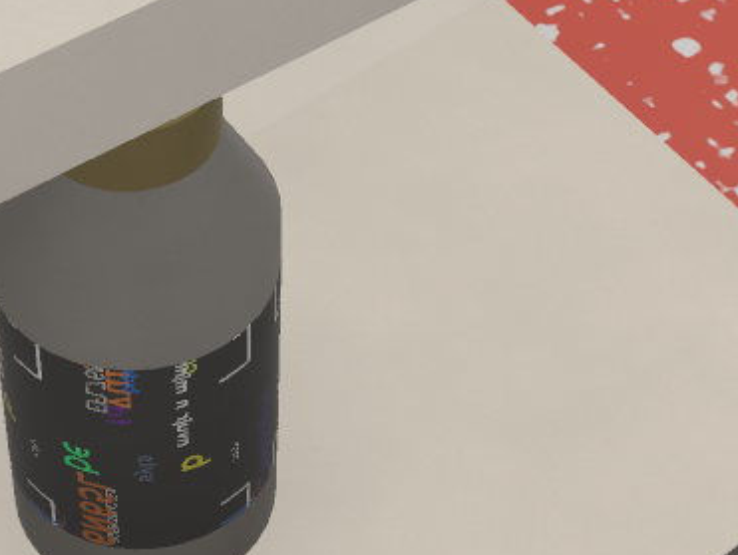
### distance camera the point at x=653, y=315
Roughly 19.3 in.

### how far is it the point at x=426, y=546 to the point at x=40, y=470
Roughly 3 in.

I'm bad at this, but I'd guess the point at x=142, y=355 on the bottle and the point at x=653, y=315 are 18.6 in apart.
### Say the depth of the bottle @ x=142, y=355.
Roughly 15.3 in.

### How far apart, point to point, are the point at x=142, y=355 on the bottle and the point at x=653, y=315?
Roughly 5.5 in.

